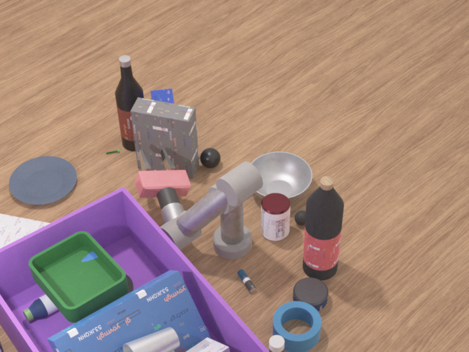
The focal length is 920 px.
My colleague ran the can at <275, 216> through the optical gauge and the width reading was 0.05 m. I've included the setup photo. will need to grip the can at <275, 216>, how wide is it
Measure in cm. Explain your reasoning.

Real span = 5.0 cm (as stated)
No estimate is needed, so the answer is 5.0 cm.
